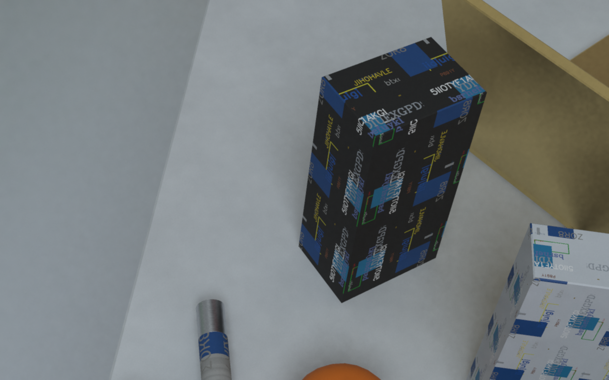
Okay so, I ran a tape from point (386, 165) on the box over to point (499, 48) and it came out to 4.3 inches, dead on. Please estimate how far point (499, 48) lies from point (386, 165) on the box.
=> 4.3 inches
